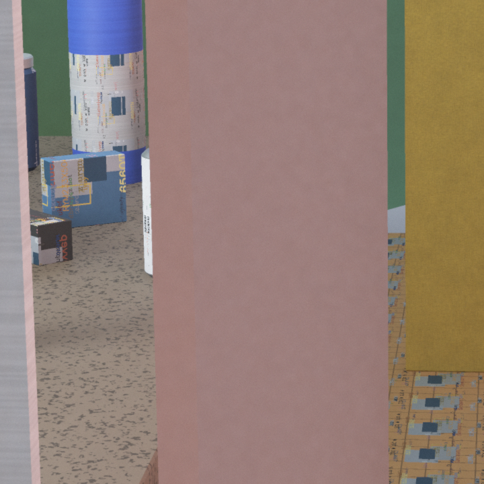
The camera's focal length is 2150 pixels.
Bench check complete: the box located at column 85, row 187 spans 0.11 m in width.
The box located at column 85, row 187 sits 2.76 m from the camera.
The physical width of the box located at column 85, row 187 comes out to 0.11 m.
